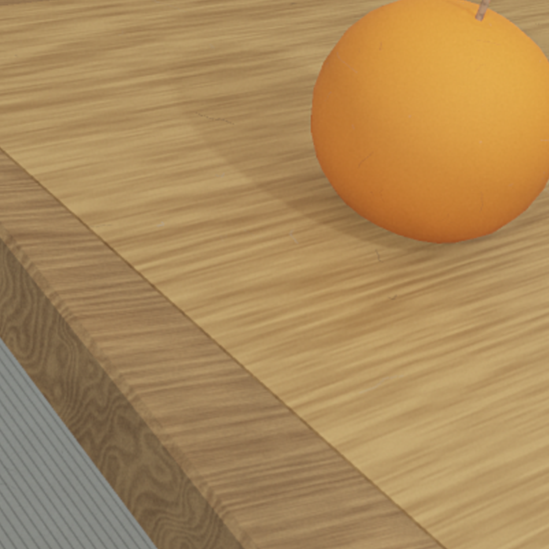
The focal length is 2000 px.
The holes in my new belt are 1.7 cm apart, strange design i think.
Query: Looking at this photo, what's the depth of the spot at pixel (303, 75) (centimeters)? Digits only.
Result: 70.8
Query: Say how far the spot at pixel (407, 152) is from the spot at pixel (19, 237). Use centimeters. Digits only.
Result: 11.6
